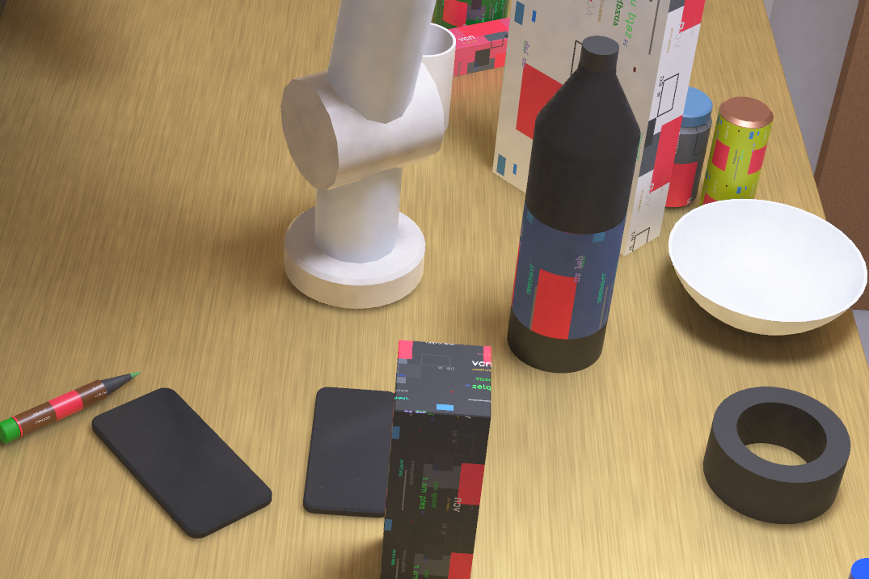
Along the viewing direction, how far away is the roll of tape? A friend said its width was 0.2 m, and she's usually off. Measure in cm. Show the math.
Actual size ≈ 11.2 cm
Edges: (708, 438), (843, 472)
Size in pixels = √((843 - 708)² + (472 - 438)²) = 139 px
Focal length ≈ 1710 px
Depth = focal length × actual size / size in pixels = 1710 × 11.2 / 139 = 137.8 cm
